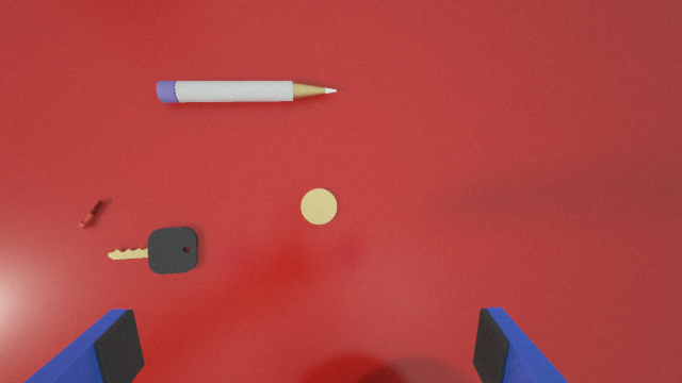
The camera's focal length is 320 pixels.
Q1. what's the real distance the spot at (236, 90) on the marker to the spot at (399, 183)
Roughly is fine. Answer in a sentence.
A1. In the real scene, the spot at (236, 90) on the marker and the spot at (399, 183) are separated by 0.12 m, point to point.

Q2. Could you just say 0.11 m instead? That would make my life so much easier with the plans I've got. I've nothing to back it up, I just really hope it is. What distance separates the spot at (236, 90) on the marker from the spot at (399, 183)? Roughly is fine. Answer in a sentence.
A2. Measured in 3D, the distance from the spot at (236, 90) on the marker to the spot at (399, 183) is 0.12 m.

